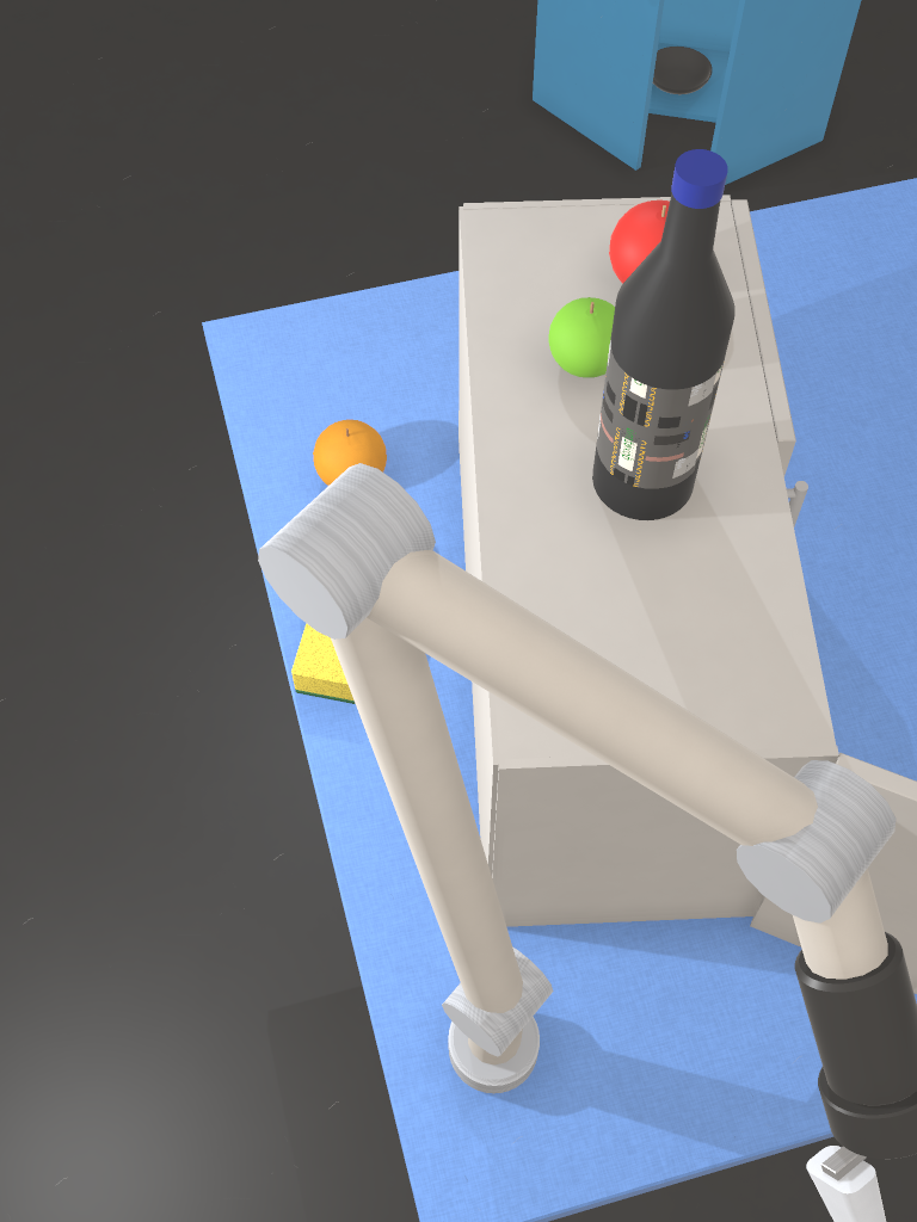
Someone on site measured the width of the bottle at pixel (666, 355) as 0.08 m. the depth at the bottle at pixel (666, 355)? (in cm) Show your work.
Physical span = 8.0 cm (given)
Edges: (612, 321), (726, 347)
Span in the image = sqrt((726 - 612)**2 + (347 - 321)**2) = 117 px
Focal length ~ 1450 px
Depth = focal length * physical span / span in the image = 1450 * 8.0 / 117 = 99.1 cm
